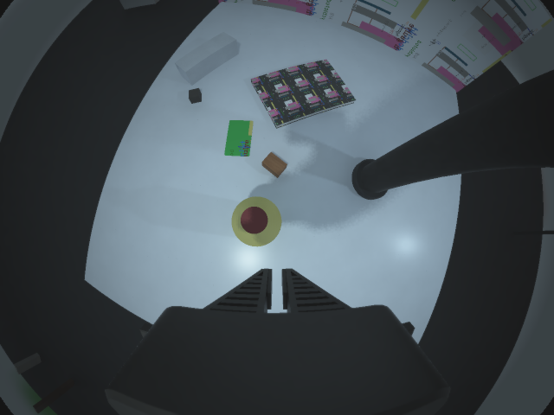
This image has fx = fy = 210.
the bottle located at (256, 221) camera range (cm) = 23
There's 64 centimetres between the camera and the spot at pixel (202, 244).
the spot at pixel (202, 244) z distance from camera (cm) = 64
